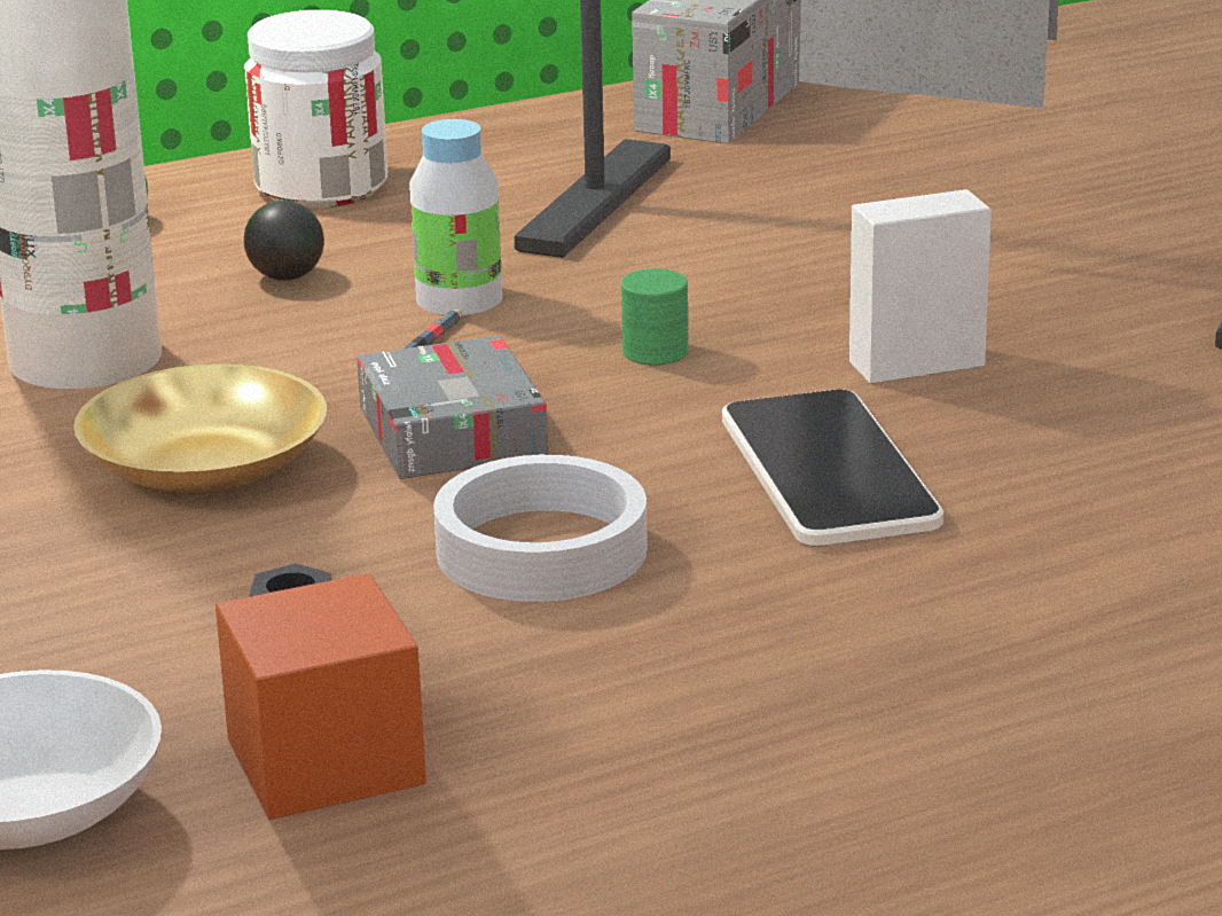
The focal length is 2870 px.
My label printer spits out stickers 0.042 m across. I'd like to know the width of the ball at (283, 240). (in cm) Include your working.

Depth ≈ 151.8 cm
Edges: (255, 212), (312, 268)
Span in pixels = √((312 - 255)² + (268 - 212)²) = 80 px
Physical span = depth · span in pixels / focal length = 151.8 · 80 / 2870 = 4.2 cm
